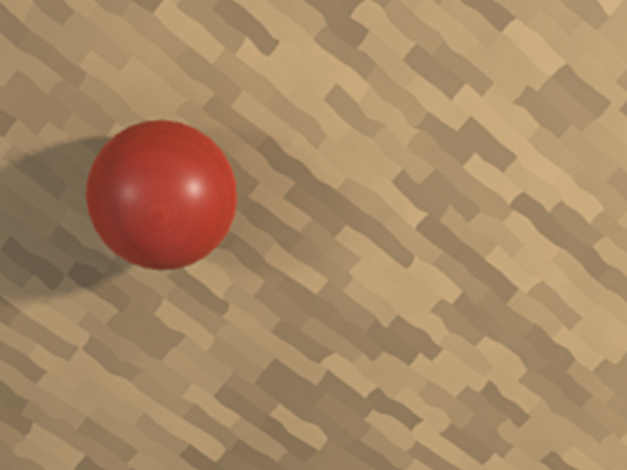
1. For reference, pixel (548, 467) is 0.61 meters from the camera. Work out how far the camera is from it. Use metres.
The z-distance from the camera to pixel (548, 467) is 0.61 meters.
